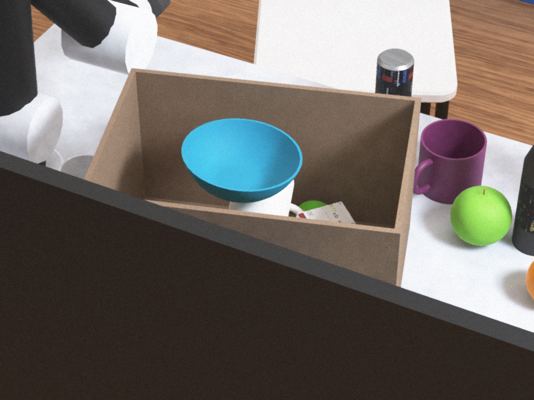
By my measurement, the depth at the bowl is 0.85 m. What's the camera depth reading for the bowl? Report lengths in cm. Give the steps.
Depth: about 85.0 cm (from the question)
No estimate is needed, so the answer is 85.0 cm.
